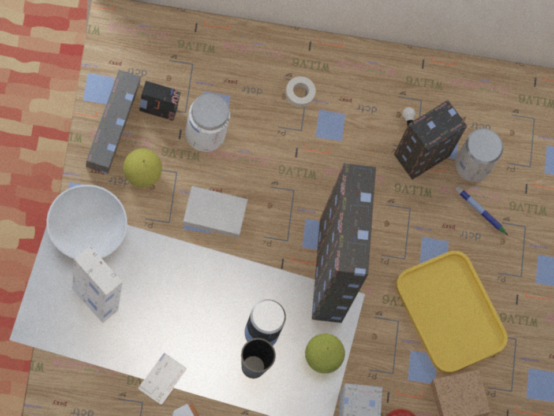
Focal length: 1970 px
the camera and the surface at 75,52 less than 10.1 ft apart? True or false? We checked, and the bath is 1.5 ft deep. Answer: false
